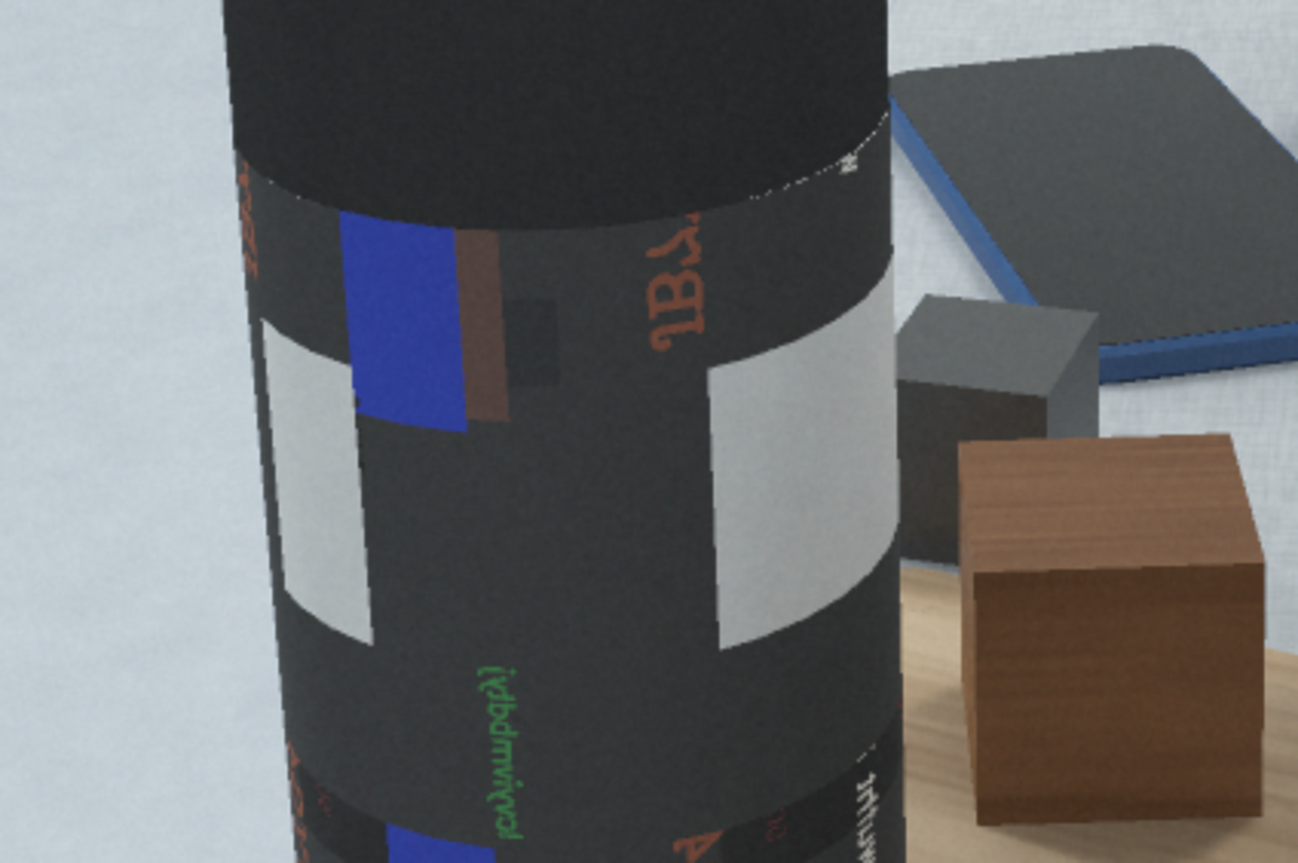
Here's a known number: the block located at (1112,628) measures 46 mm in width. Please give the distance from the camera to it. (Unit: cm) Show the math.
True span = 4.6 cm (as stated)
Opposite edges: (964, 634), (1263, 624)
Span in pixels = √((1263 - 964)² + (634 - 624)²) = 299 px
Focal length ≈ 3630 px
Distance = focal length · true span / span in pixels = 3630 · 4.6 / 299 = 55.8 cm
